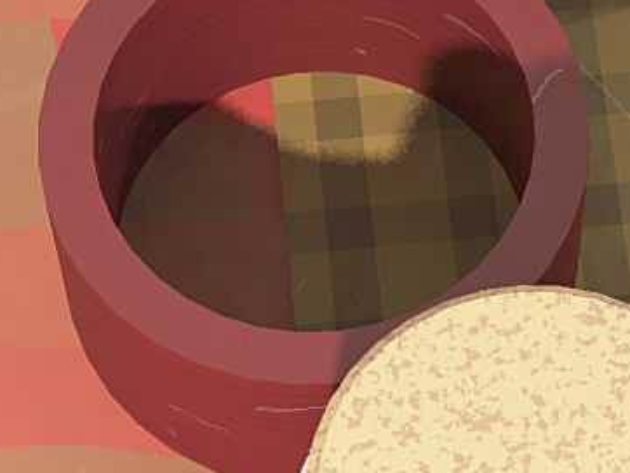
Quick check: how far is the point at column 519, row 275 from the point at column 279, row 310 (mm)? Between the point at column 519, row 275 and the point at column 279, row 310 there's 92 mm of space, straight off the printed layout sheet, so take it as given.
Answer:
92 mm.
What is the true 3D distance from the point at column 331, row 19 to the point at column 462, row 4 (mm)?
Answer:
46 mm.
